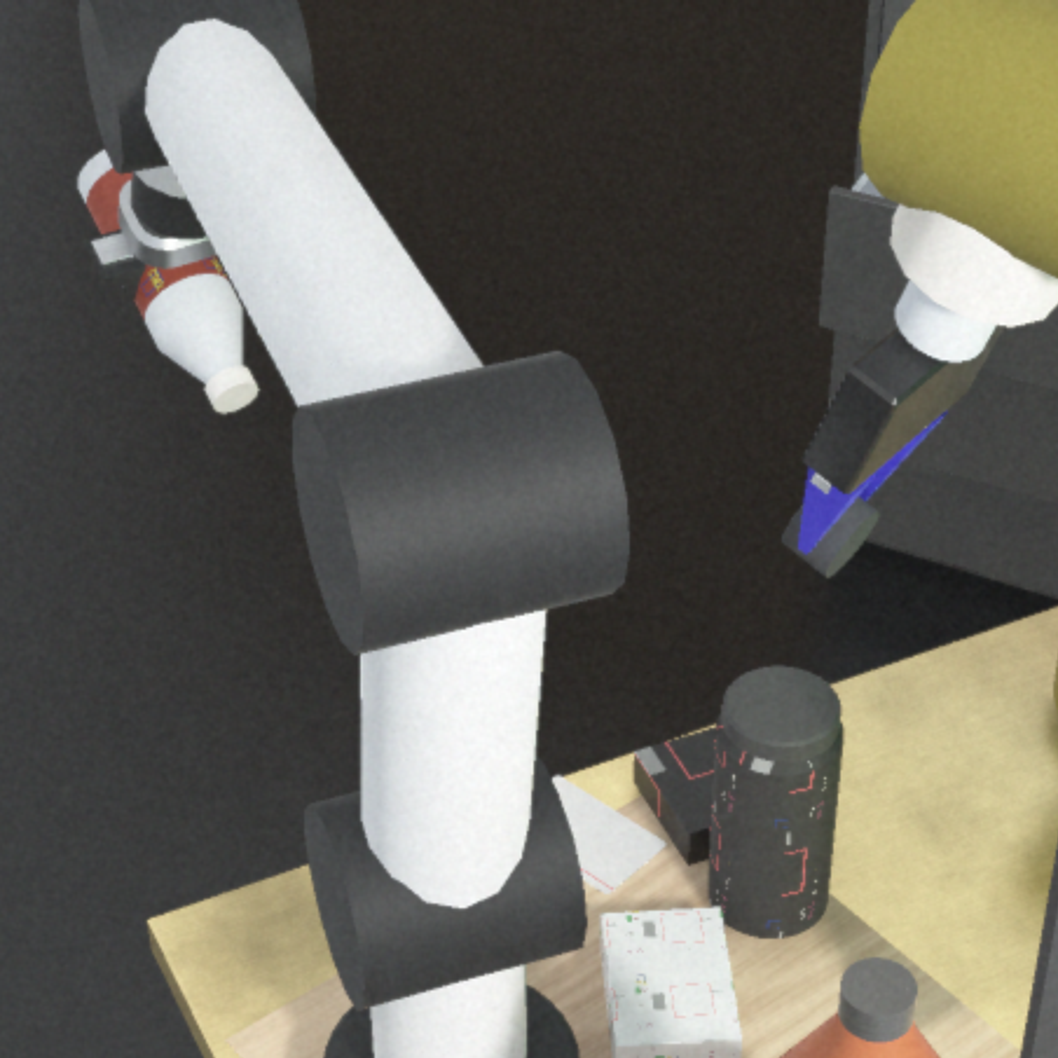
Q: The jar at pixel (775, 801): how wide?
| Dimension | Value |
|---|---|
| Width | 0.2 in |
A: About 0.2 ft, going by the photo. Is 0.2 in a typo?
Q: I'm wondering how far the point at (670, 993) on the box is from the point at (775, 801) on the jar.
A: About 0.4 ft apart.
